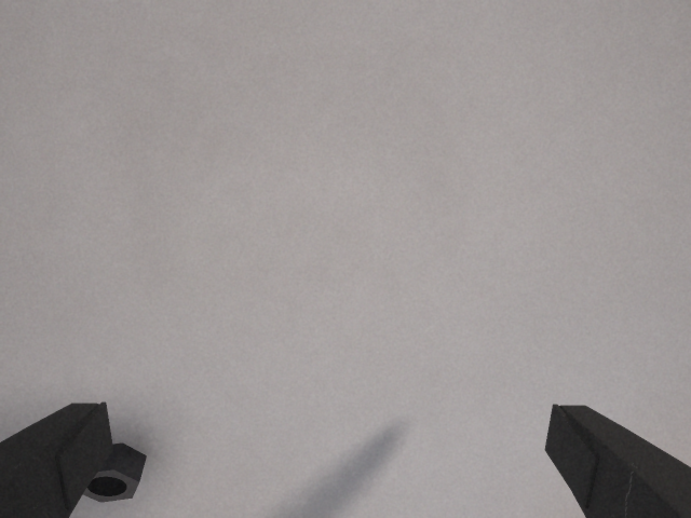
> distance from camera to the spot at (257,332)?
Around 13.4cm.
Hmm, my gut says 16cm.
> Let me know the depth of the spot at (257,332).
Around 13.4cm.
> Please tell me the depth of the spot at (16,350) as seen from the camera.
Around 12.7cm.
